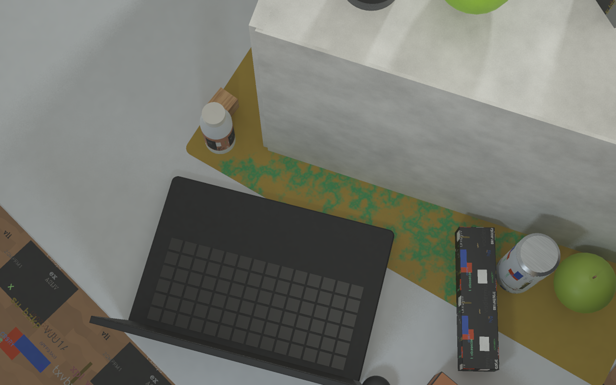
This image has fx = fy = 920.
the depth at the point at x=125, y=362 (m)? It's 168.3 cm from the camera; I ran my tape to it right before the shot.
1.683m
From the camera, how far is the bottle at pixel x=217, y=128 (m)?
1.095m
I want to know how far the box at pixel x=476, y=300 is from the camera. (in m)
1.091m
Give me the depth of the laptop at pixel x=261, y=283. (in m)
1.116m
